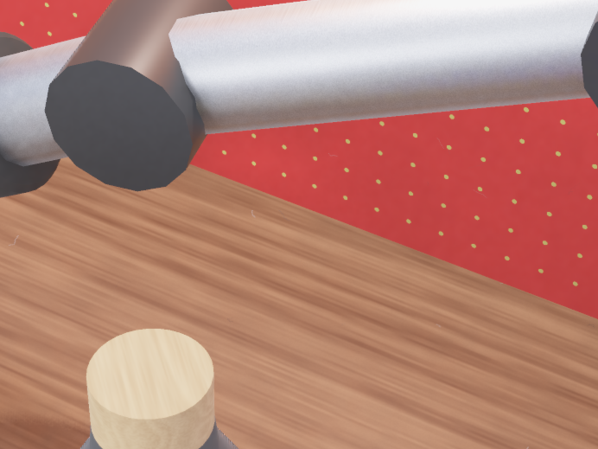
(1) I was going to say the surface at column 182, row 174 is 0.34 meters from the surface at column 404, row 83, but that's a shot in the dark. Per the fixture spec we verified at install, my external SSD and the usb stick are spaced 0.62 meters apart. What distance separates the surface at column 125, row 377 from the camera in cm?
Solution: ~39.8 centimeters
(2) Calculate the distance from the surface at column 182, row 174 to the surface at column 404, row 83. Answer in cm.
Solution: ~35.7 centimeters
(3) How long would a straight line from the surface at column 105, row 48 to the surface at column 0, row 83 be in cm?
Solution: ~6.9 centimeters
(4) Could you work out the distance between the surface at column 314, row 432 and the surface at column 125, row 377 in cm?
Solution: ~41.4 centimeters
